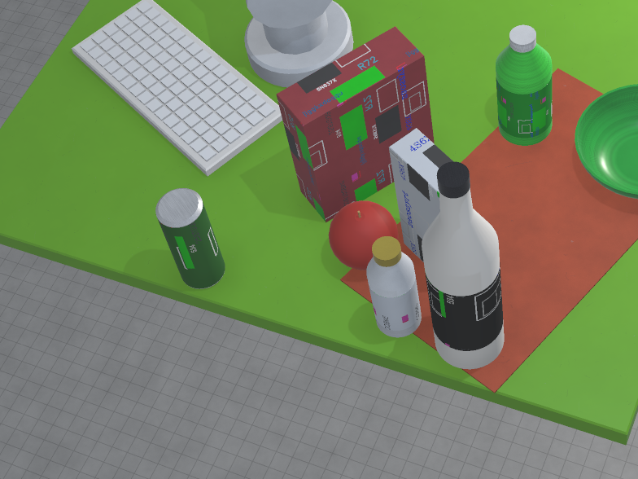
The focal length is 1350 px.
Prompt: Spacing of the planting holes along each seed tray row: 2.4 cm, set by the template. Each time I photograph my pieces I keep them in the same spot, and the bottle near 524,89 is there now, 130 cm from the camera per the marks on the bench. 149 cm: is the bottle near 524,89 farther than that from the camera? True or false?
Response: false

